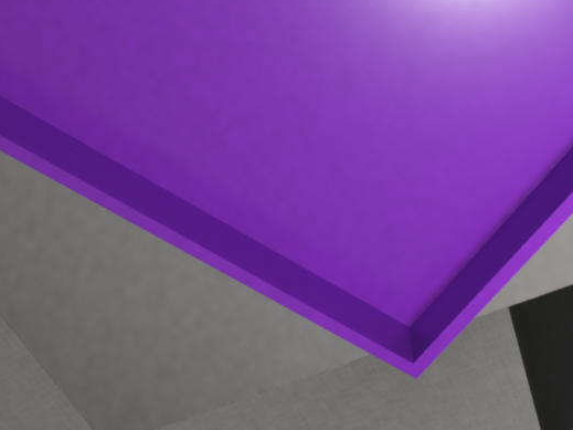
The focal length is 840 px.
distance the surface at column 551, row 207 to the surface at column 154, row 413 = 0.235 m
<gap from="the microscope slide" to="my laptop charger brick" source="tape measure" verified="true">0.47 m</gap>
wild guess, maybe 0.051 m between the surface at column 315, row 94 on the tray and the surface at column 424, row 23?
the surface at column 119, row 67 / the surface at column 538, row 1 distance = 0.17 m
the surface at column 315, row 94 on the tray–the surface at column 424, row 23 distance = 0.053 m
